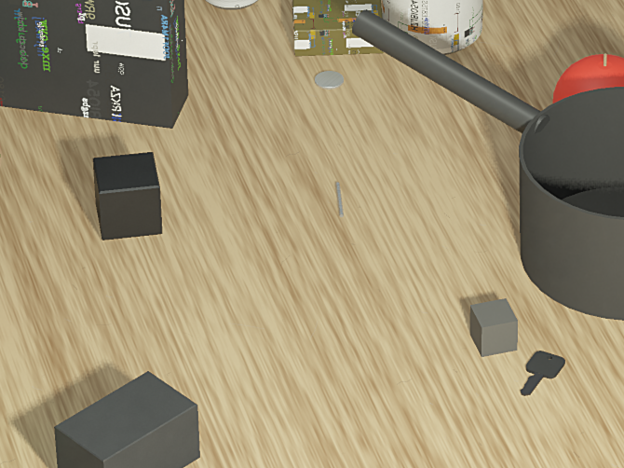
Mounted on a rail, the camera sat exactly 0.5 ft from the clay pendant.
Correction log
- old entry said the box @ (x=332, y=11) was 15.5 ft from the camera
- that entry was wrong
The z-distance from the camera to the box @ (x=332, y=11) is 9.7 ft.
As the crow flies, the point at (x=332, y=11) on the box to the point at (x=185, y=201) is 0.8 ft.
